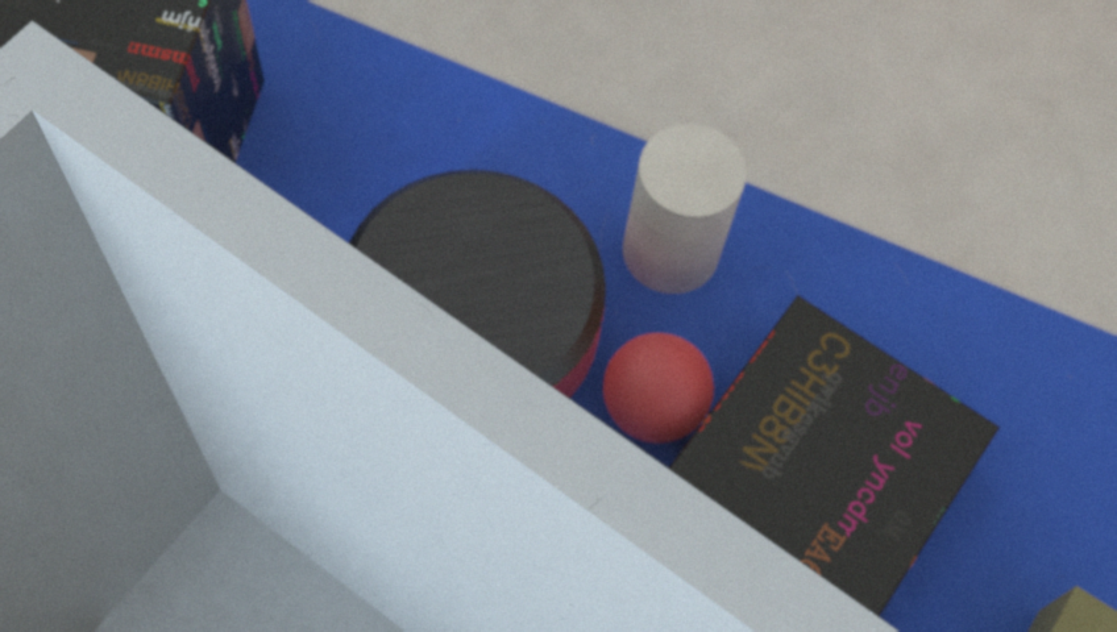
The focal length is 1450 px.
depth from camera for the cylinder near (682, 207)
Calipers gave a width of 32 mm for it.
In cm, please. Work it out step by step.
Real size ≈ 3.2 cm (your figure)
Edges: (634, 192), (730, 225)
Apparent size = √((730 − 634)² + (225 − 192)²) = 102 px
Distance = focal length × real size / apparent size = 1450 × 3.2 / 102 = 45.5 cm
